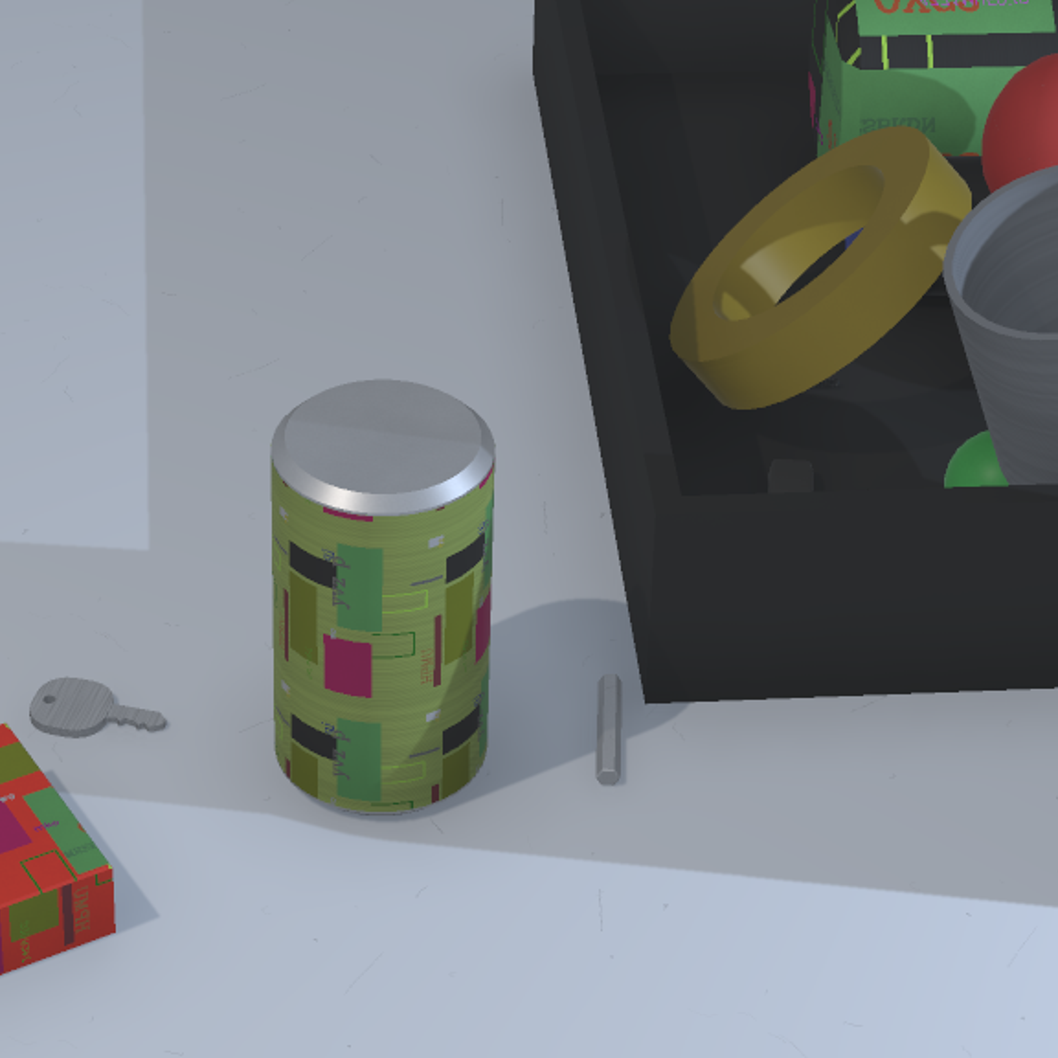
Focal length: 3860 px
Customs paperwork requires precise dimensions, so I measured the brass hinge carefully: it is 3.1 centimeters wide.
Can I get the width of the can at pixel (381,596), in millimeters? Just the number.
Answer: 64
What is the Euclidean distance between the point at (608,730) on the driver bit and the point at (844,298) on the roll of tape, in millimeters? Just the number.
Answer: 176
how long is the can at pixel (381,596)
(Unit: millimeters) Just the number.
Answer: 133
